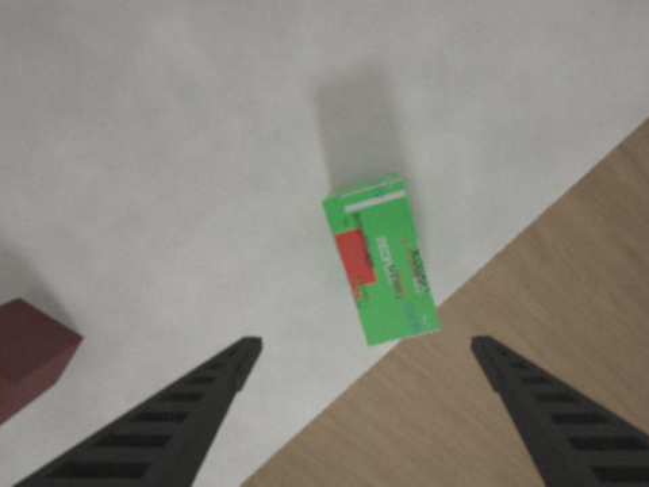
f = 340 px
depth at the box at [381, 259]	0.181m.
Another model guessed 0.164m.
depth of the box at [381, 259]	0.181m.
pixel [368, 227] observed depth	0.178m.
